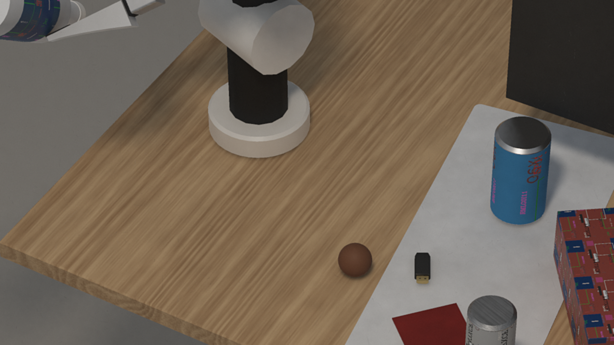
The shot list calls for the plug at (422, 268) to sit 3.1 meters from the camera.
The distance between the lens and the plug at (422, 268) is 2.6 meters.
